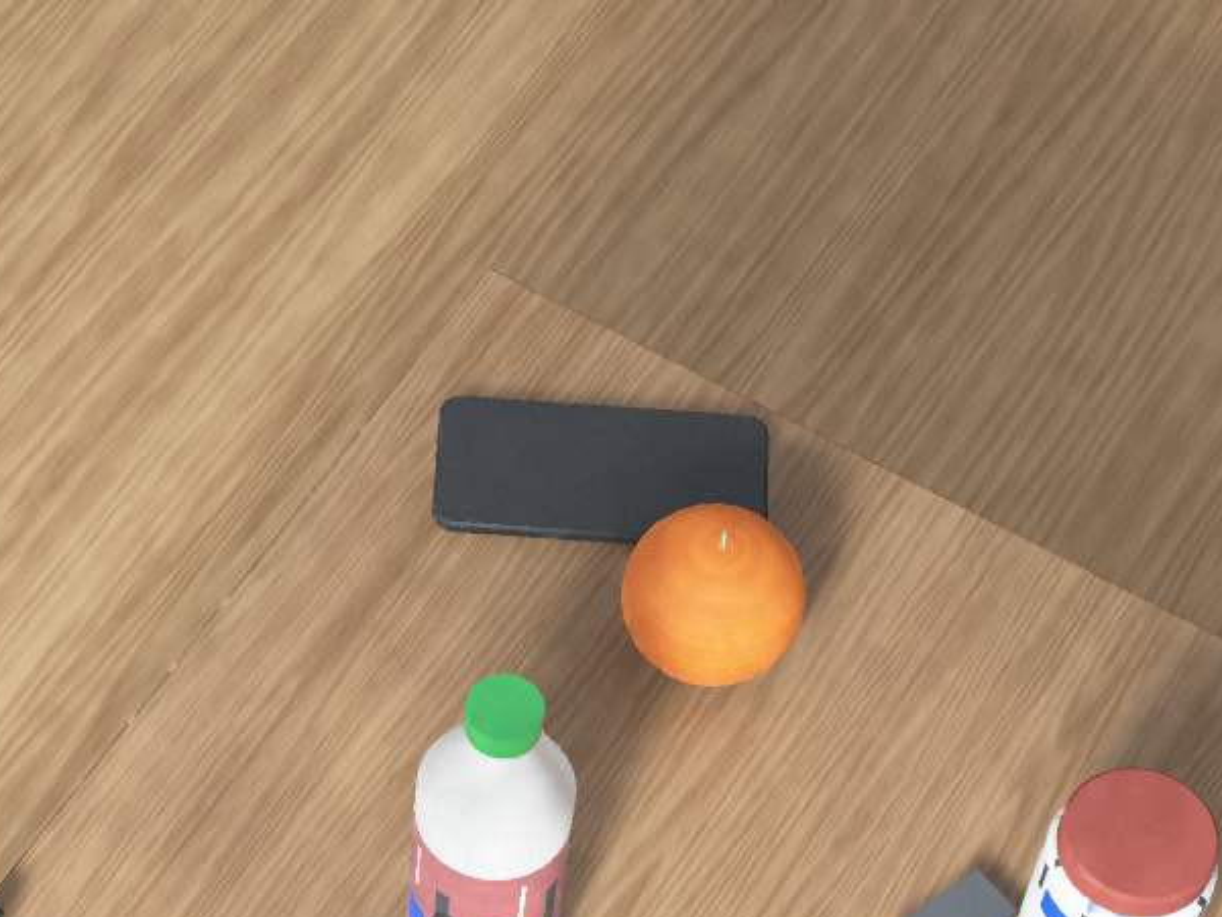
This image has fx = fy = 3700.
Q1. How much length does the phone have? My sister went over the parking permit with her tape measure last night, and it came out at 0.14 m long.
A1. Roughly 0.15 m.

